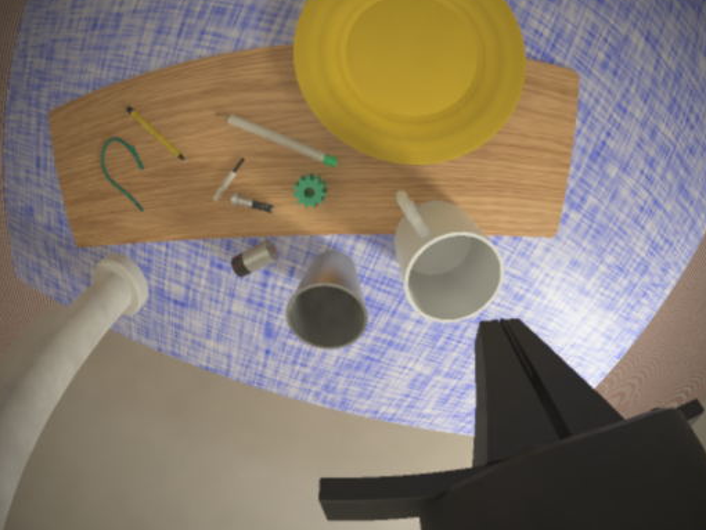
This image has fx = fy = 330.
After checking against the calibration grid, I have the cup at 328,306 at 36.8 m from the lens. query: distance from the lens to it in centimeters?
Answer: About 36.8 cm, going by the photo. Is 36.8 m a typo?
